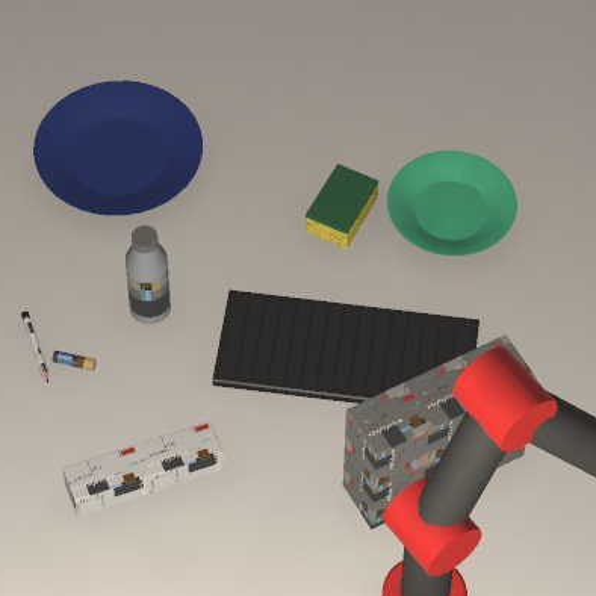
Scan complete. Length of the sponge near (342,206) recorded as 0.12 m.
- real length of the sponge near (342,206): 0.12 m
